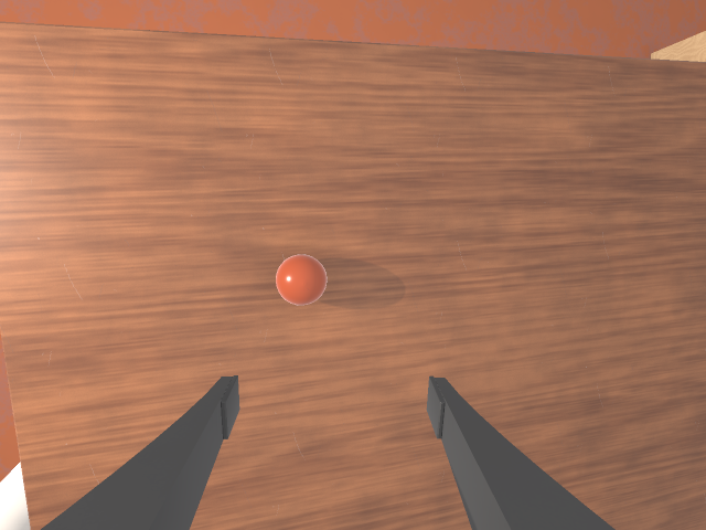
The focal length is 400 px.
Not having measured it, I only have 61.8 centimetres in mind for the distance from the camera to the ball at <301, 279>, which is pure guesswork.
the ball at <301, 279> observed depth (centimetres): 33.8
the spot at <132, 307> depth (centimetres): 35.2
